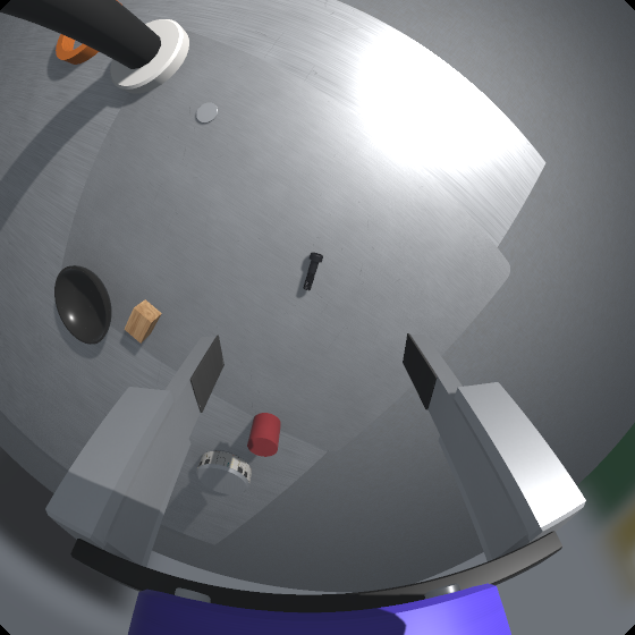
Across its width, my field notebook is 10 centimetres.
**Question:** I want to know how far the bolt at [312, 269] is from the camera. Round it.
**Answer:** 25 centimetres

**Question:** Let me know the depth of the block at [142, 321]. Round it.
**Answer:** 25 centimetres

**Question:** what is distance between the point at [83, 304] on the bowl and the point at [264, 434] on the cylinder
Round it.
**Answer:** 29 centimetres

